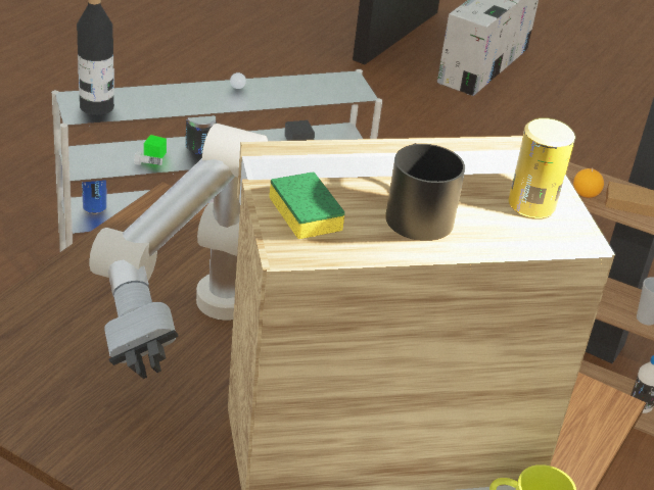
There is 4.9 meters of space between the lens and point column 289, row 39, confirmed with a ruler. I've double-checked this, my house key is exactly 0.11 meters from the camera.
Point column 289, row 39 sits 4.9 meters from the camera.
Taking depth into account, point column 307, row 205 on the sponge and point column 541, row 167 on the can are 0.31 meters apart.
